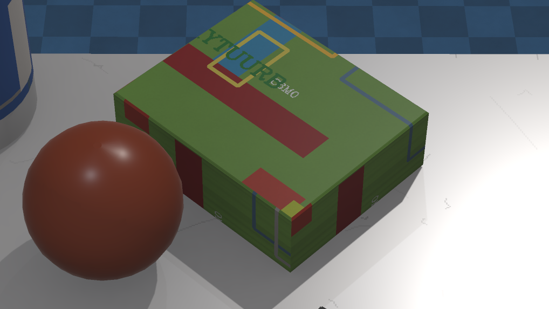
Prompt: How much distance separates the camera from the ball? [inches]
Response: The camera is 21 inches from the ball.

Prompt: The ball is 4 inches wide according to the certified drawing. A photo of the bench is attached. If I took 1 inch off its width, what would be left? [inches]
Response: Going by the figure you gave, it's 3 inches.

